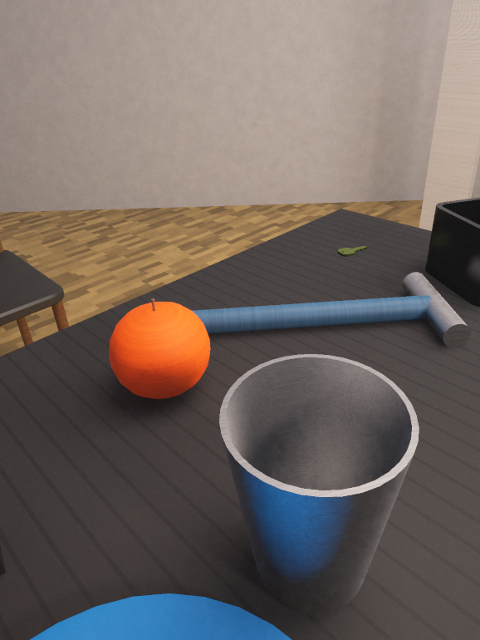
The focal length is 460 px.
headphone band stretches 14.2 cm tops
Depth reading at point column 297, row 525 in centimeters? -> 19.7 cm.
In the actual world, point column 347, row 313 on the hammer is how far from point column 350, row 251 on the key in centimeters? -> 19.2 cm.
